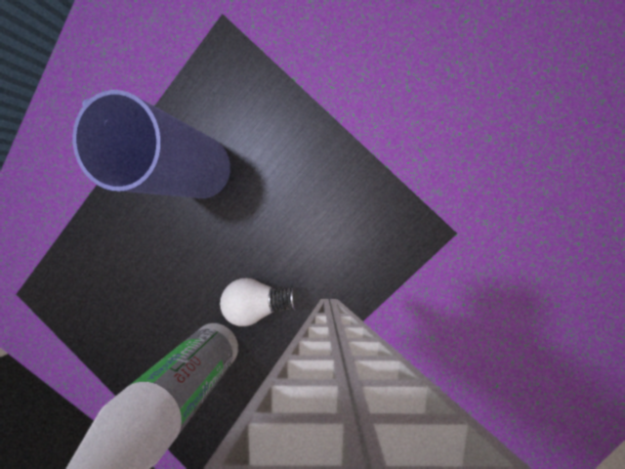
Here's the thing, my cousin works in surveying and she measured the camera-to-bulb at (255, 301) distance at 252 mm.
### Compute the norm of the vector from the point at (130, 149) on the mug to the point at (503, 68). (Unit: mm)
361 mm

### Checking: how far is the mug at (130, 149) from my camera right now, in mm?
233 mm

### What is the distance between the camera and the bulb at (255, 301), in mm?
252 mm

